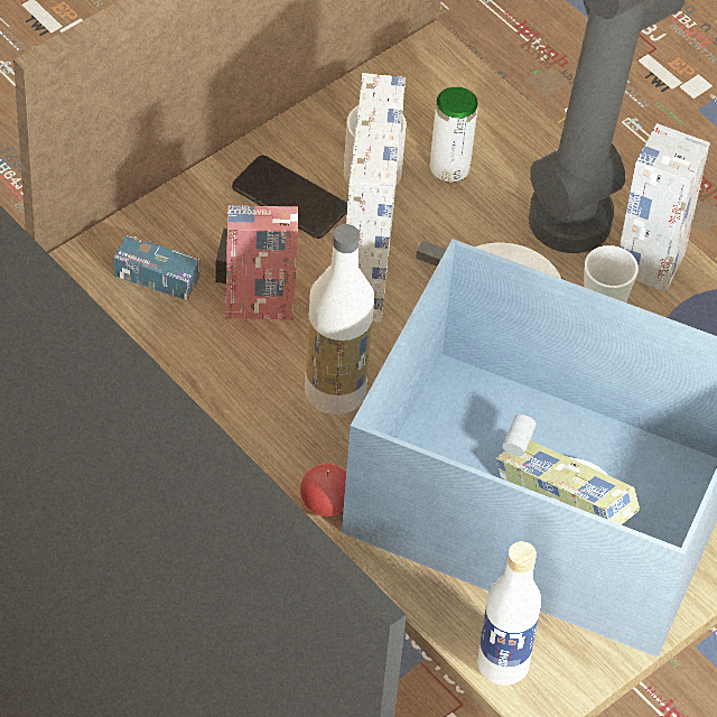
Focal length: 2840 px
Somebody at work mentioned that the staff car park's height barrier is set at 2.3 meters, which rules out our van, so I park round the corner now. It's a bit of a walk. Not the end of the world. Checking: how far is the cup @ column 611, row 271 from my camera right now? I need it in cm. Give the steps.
Actual size ≈ 6.7 cm
Endpoints: (584, 261), (634, 279)
Apparent size = √((634 - 584)² + (279 - 261)²) = 53 px
Distance from the camera = focal length × actual size / apparent size = 2840 × 6.7 / 53 = 359.0 cm
